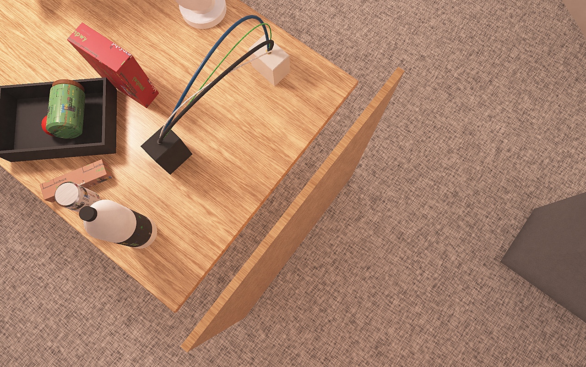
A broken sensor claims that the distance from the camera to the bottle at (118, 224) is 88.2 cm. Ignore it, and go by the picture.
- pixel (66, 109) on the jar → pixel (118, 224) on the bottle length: 40.4 cm
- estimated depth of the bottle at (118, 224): 92.2 cm
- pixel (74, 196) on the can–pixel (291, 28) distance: 164.3 cm
